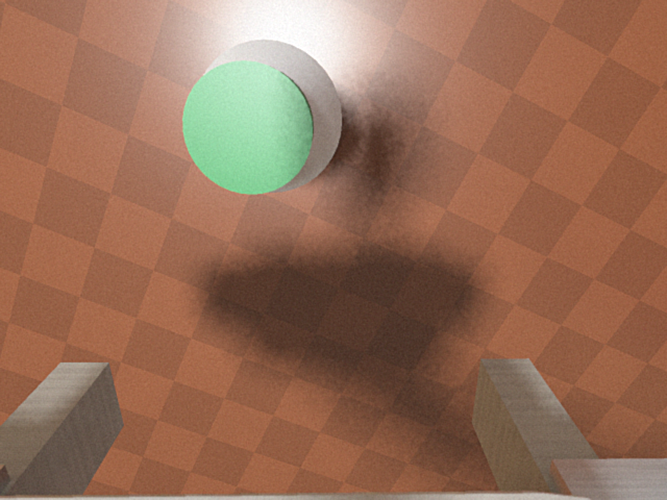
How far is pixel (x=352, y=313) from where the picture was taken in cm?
About 26.4cm
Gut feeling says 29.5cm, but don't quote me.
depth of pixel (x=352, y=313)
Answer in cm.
About 26.4cm
